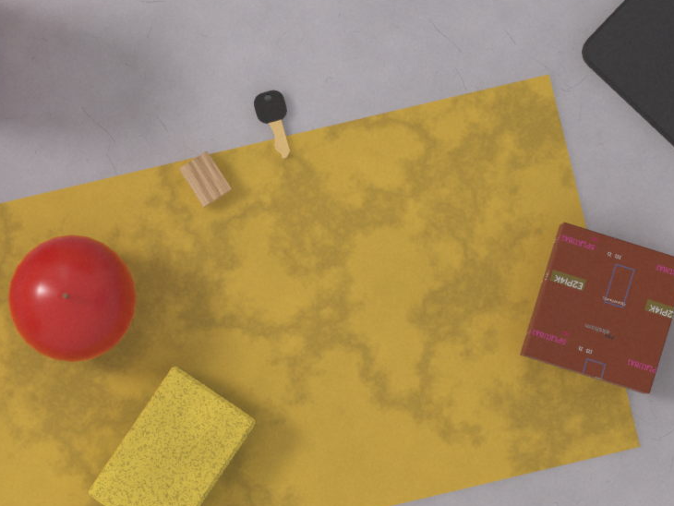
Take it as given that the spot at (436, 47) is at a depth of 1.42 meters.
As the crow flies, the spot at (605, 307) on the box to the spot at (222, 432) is 0.23 meters.
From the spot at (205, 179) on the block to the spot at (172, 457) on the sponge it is 0.16 meters.
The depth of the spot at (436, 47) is 1.42 meters.
